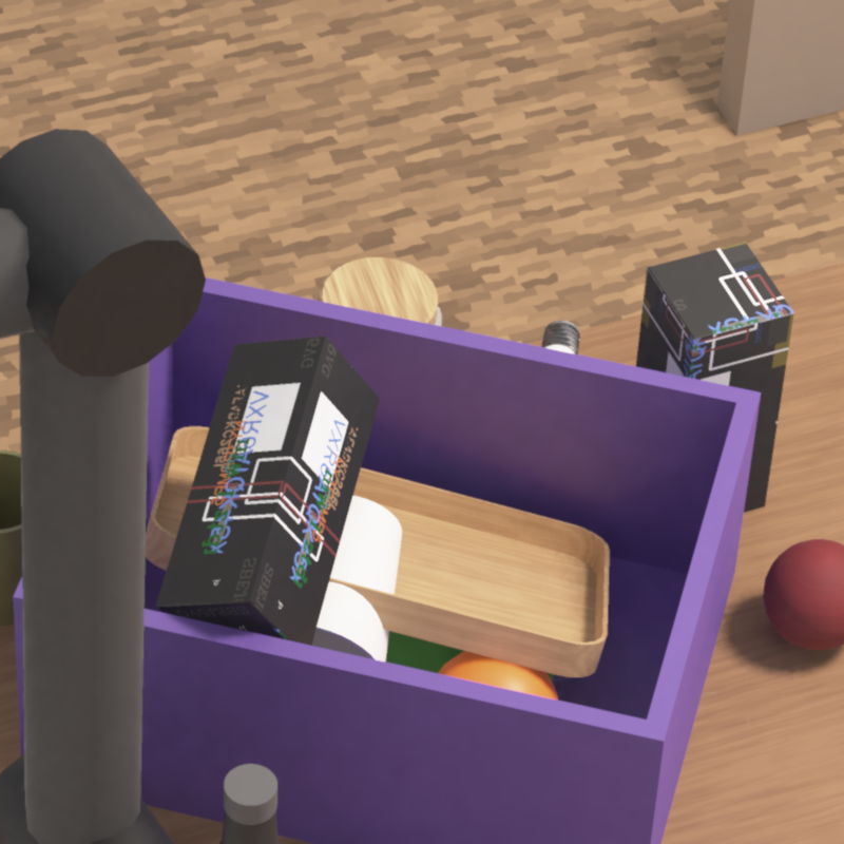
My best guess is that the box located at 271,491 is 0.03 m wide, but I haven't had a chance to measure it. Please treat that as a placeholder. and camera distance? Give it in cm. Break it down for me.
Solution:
Actual span ≈ 9.7 cm
Edges: (200, 462), (350, 503)
Apparent span = √((350 − 200)² + (503 − 462)²) = 156 px
Focal length ≈ 3990 px
Depth = focal length × actual span / apparent span = 3990 × 9.7 / 156 = 248.1 cm
